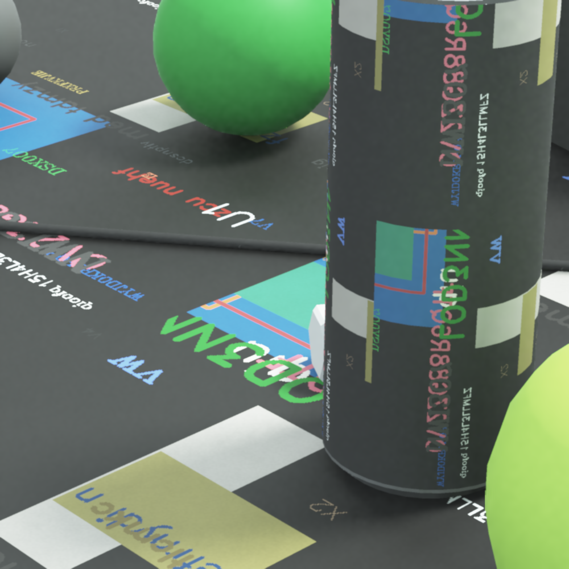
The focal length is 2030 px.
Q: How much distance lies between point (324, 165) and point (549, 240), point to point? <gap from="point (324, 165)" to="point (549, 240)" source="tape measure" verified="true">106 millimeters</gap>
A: 106 millimeters
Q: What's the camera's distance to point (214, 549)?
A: 552 millimeters
